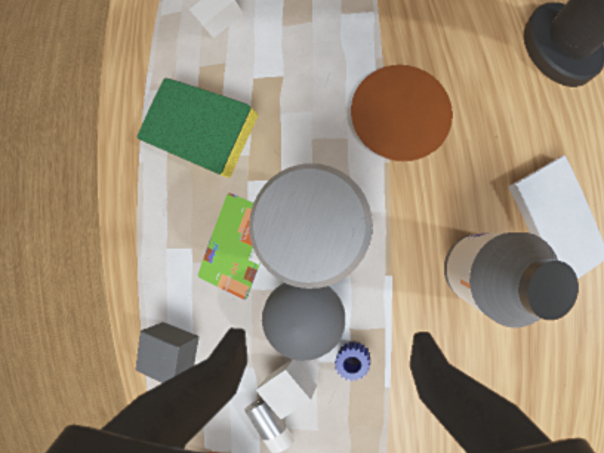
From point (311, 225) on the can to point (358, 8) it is 24.6cm.
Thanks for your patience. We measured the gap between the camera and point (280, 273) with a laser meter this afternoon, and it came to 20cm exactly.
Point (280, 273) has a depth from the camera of 20cm.
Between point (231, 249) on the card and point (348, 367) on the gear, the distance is 13.8cm.
